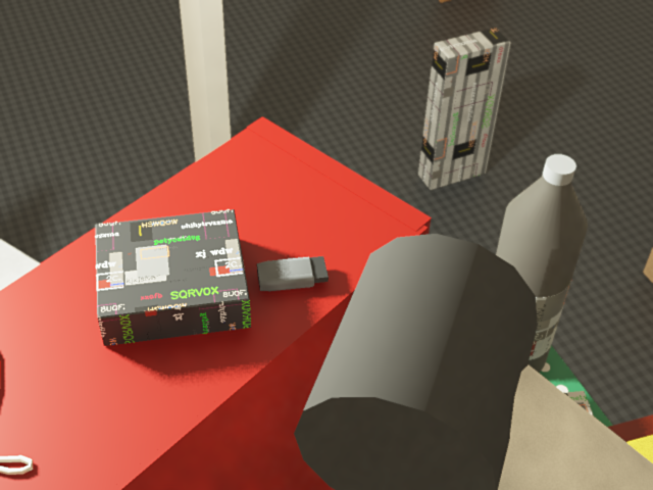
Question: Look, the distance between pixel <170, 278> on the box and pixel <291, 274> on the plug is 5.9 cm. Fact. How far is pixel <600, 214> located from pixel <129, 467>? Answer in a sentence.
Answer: It comes to 186.3 cm.

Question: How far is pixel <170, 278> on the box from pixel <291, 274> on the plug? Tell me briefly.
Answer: Using the given value, 5.9 cm.

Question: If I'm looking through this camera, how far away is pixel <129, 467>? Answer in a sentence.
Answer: That's 39.7 cm.

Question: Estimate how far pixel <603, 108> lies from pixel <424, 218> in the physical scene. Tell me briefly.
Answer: Straight line: 201.6 cm.

